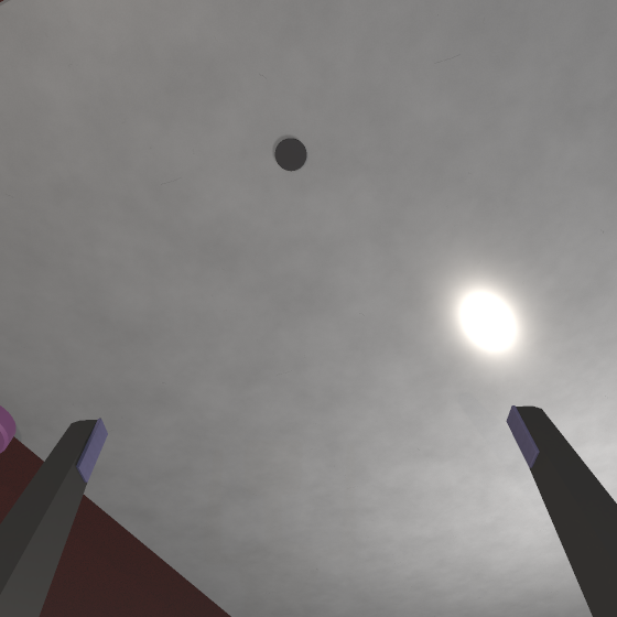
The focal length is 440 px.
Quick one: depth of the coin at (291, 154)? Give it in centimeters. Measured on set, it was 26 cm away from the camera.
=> 26 cm
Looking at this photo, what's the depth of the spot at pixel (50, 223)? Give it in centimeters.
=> 28 cm
